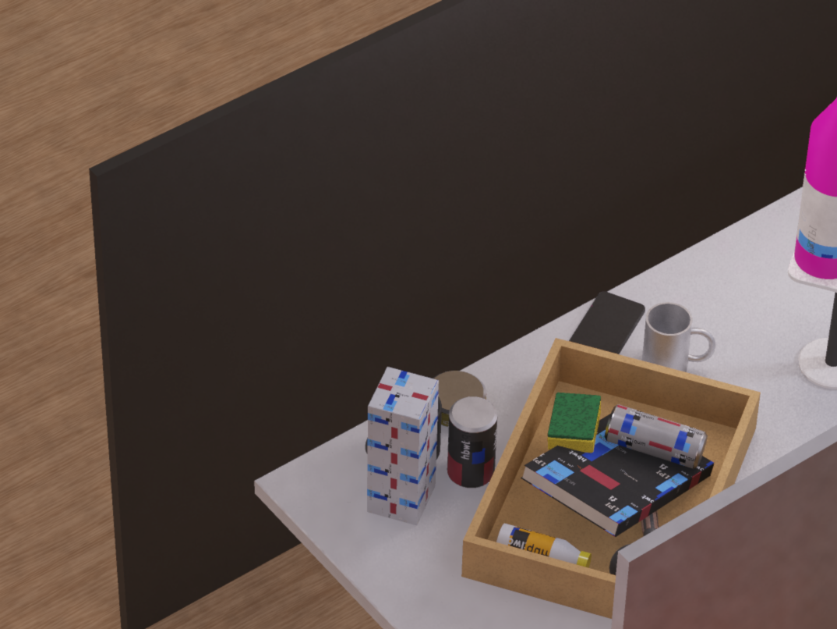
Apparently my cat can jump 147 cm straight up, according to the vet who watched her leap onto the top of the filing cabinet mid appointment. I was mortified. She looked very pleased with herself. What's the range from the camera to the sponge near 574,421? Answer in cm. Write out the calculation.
Real size ≈ 6.5 cm
Edges: (550, 420), (598, 424)
Apparent size = √((598 - 550)² + (424 - 420)²) = 48 px
Focal length ≈ 3490 px
Depth = focal length · real size / apparent size = 3490 · 6.5 / 48 = 472.6 cm
